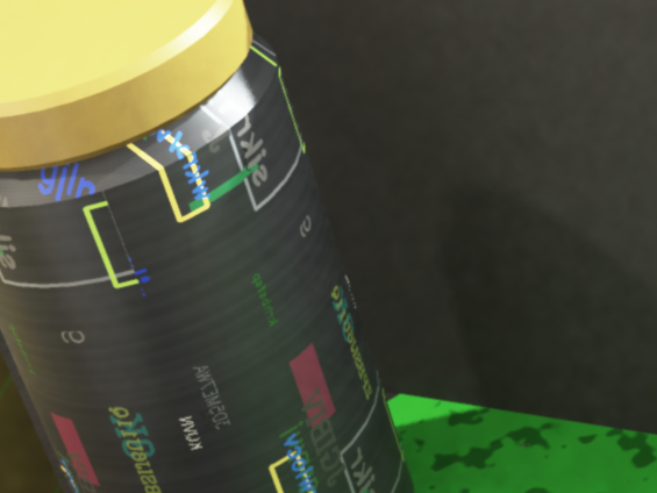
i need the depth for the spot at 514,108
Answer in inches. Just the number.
15.6
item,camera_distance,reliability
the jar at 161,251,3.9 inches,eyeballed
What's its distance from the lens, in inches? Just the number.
13.7
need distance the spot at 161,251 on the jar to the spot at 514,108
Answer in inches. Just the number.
3.6
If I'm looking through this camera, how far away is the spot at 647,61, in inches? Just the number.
14.5
